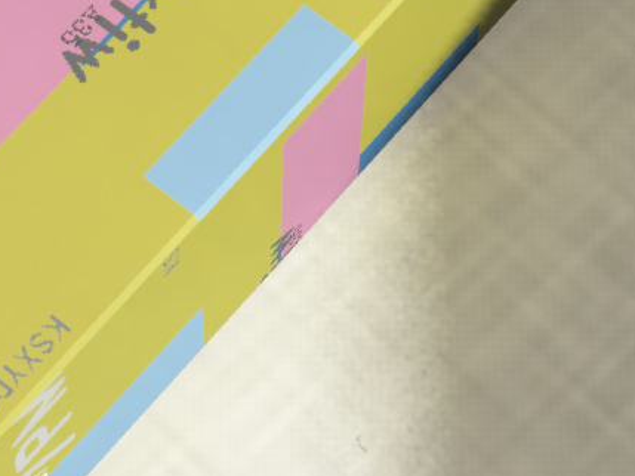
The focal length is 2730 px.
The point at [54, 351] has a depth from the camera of 12 inches.
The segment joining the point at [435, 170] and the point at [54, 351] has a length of 3 inches.
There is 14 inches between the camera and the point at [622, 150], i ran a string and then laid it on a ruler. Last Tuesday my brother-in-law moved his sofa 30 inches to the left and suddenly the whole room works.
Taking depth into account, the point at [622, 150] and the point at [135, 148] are 3 inches apart.
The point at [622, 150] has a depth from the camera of 14 inches.
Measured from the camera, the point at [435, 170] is 14 inches away.
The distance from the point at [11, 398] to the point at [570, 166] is 4 inches.
